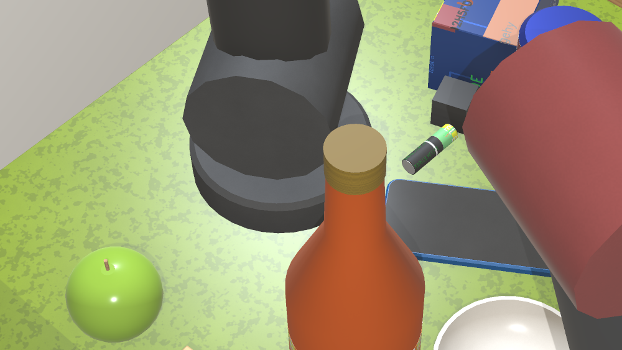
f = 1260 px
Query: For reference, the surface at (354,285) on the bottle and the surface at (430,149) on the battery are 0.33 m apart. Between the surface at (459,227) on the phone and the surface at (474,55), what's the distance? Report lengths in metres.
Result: 0.14
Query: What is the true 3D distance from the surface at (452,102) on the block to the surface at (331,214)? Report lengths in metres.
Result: 0.37
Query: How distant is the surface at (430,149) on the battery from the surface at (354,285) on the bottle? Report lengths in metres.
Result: 0.33
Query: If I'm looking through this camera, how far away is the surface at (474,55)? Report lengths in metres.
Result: 0.95
